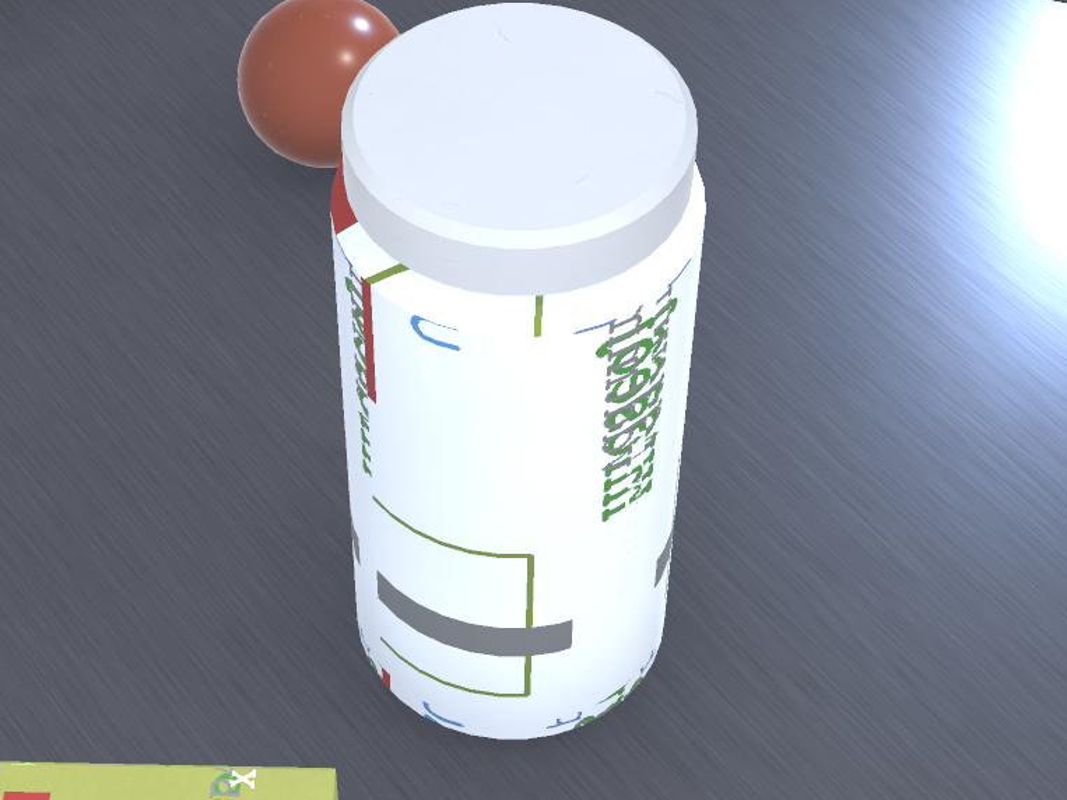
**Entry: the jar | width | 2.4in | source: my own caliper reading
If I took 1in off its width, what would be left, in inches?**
1.4in

